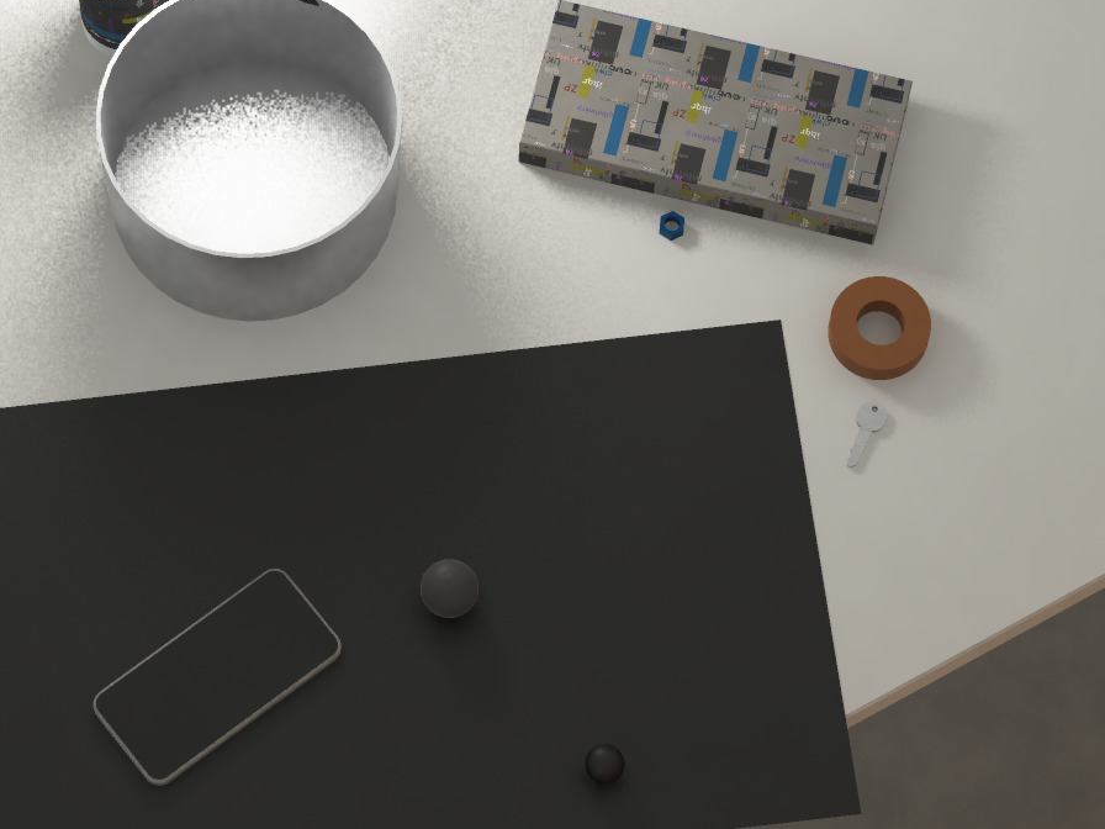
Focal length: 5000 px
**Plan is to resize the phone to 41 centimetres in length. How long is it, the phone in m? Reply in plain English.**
close to 0.15 m

